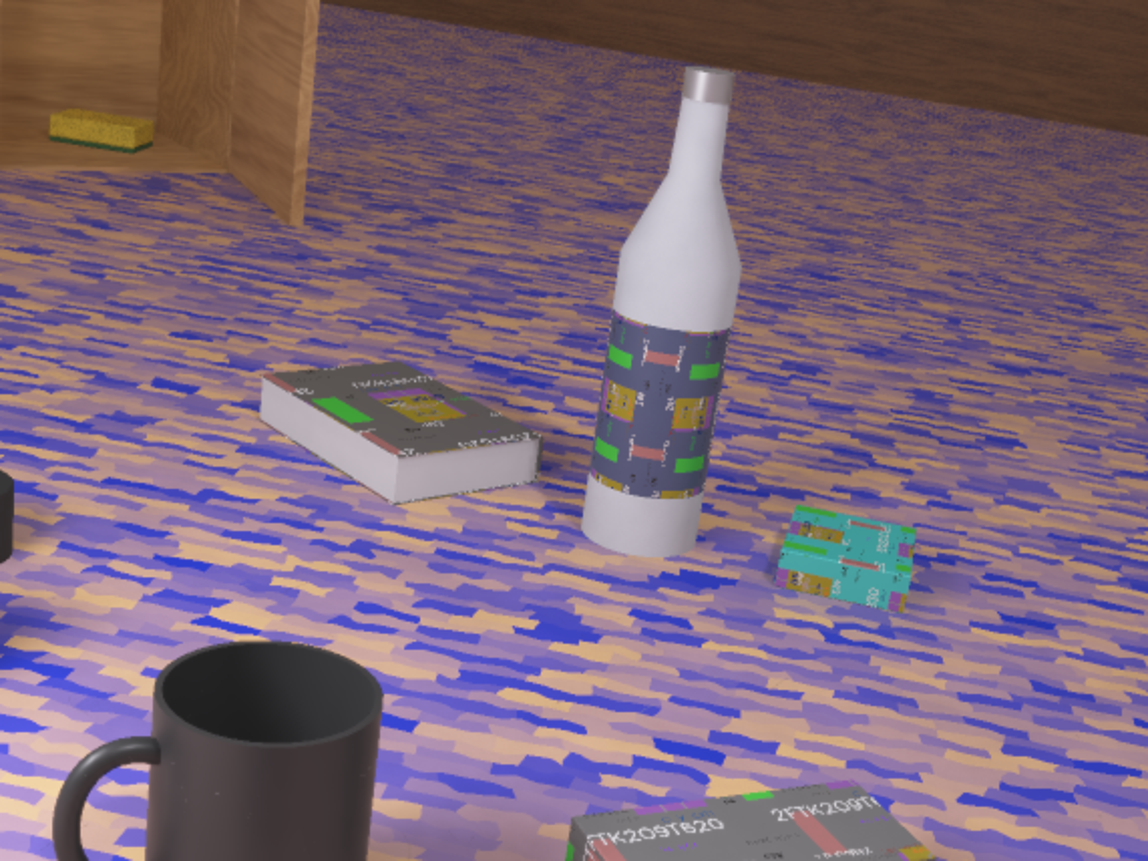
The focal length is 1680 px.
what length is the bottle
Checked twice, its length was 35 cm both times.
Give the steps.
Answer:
True size: about 35.0 cm (as stated)
So the length is 35.0 cm.
